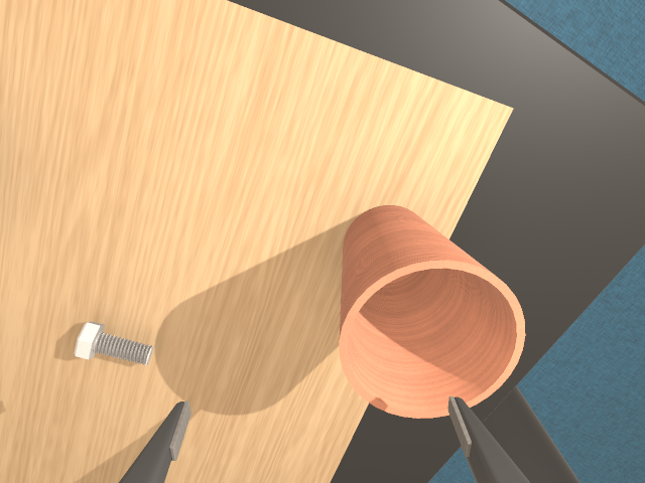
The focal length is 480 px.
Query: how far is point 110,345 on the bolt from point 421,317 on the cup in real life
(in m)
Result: 0.166
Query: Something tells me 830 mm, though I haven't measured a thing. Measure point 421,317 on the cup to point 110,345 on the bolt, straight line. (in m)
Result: 0.166
